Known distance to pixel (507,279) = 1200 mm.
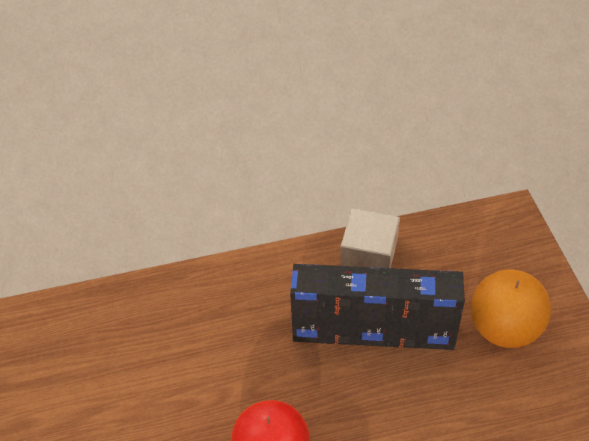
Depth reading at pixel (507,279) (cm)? 120 centimeters
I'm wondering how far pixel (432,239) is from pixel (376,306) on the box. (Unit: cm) around 23.9 centimeters
